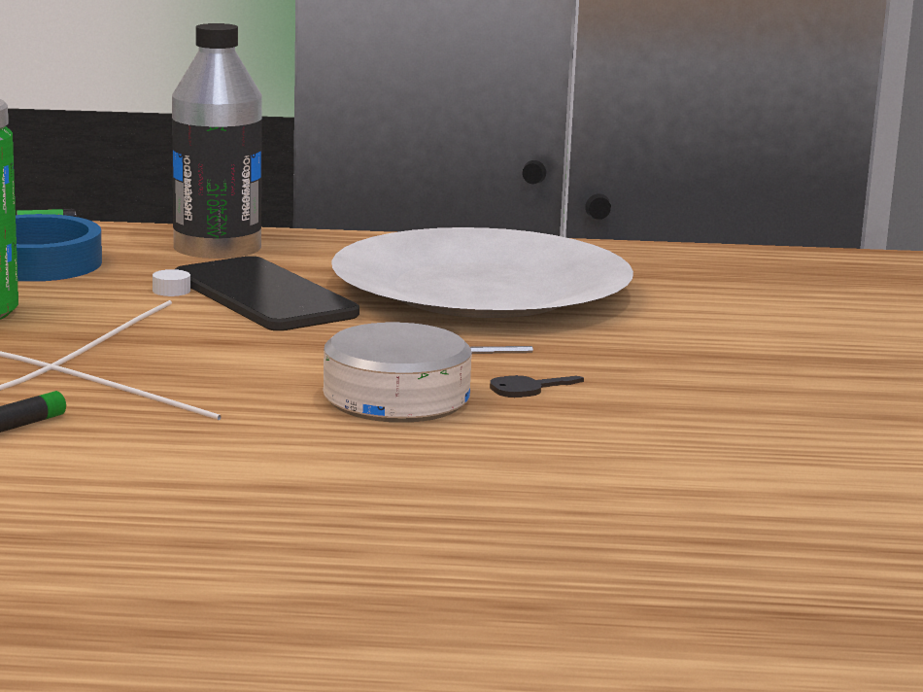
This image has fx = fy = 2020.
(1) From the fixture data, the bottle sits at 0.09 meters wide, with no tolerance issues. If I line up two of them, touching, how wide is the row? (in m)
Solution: 0.18 meters
